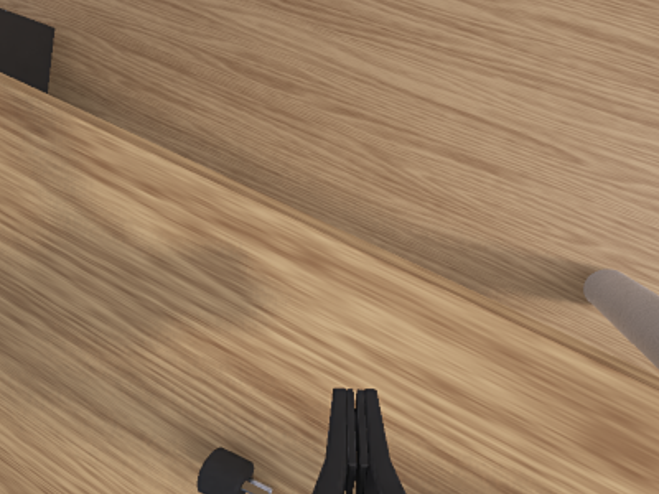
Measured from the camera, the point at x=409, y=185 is 99 centimetres away.
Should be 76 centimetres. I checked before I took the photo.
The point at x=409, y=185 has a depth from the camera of 76 centimetres.
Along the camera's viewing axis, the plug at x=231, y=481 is 19 centimetres out.
